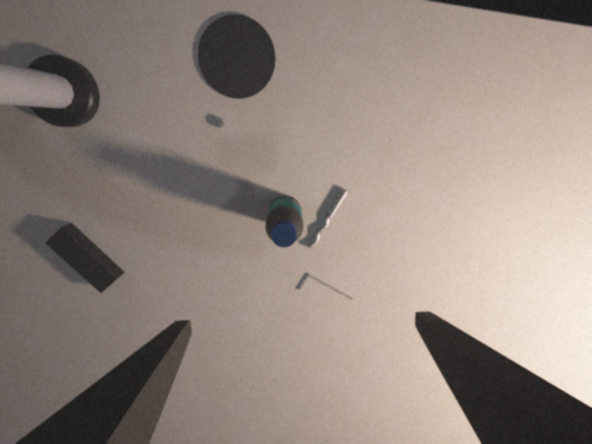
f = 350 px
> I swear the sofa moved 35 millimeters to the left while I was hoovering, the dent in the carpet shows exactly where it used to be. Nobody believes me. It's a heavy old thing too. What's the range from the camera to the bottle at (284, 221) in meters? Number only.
0.409
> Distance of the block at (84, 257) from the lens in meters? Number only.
0.508
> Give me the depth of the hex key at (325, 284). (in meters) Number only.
0.551
